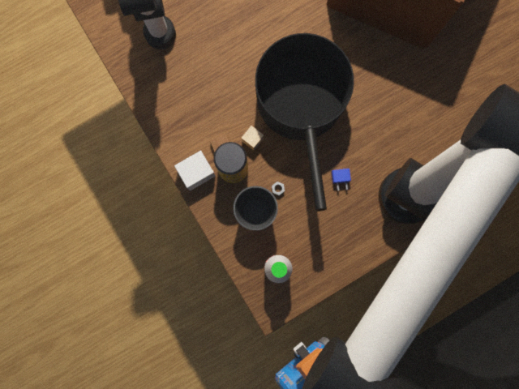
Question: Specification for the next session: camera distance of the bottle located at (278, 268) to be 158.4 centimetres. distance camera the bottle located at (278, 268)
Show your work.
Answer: Actual size ~ 5.4 cm
Edges: (264, 269), (292, 269)
Size in pixels = 292 - 264 = 28 px
Focal length ~ 520 px
Distance = focal length * actual size / size in pixels = 520 * 5.4 / 28 = 100.3 cm
